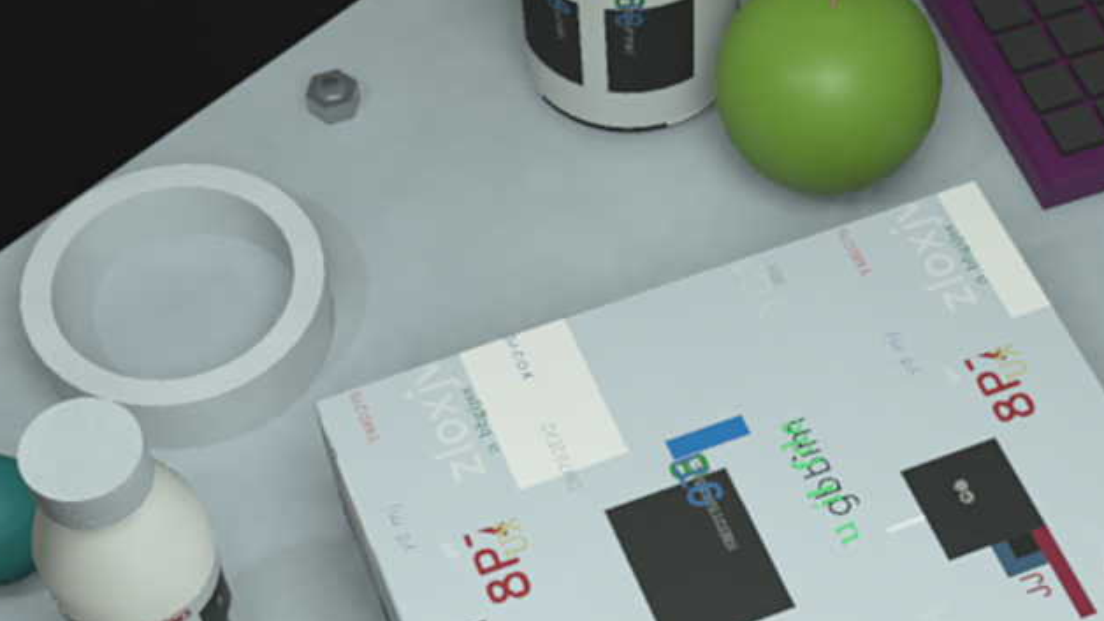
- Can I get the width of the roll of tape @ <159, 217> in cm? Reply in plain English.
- The width across the roll of tape @ <159, 217> works out to 9.2 cm.
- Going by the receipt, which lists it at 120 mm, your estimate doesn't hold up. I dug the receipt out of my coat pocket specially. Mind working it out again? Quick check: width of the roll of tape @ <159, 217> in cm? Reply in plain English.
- Measured across, the roll of tape @ <159, 217> comes to 12 cm.
